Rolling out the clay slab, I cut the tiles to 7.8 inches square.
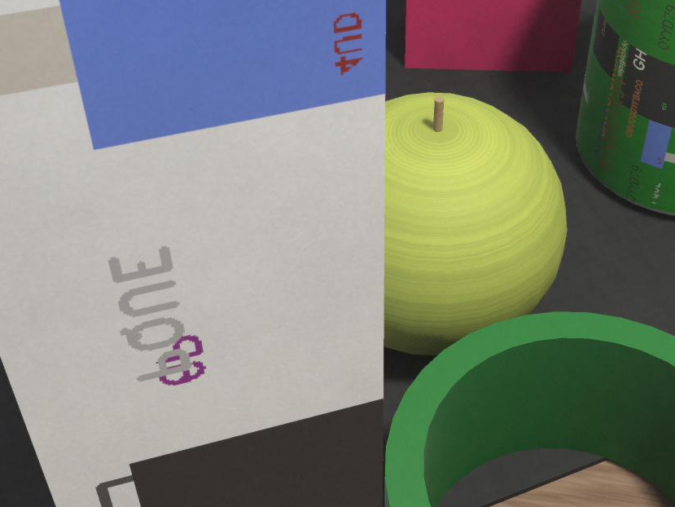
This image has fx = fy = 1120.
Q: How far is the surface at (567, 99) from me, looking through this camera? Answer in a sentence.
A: The depth of the surface at (567, 99) is 16.6 inches.
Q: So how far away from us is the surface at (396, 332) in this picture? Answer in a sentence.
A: The surface at (396, 332) sits 12.1 inches from the camera.
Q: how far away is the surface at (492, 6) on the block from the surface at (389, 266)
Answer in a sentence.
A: The straight-line distance between the surface at (492, 6) on the block and the surface at (389, 266) is 6.3 inches.
